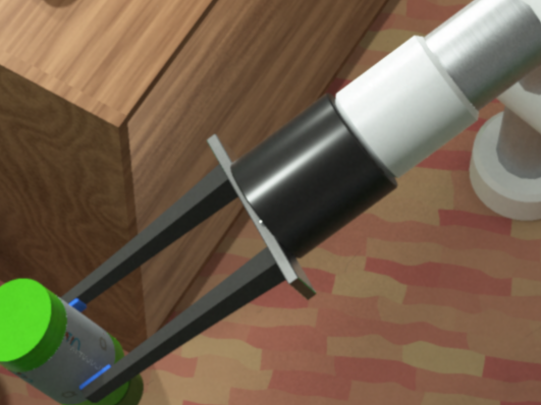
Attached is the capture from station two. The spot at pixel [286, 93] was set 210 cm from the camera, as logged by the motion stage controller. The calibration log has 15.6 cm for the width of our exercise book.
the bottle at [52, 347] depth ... 141.9 cm
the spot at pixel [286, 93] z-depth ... 210 cm
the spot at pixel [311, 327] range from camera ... 199.1 cm
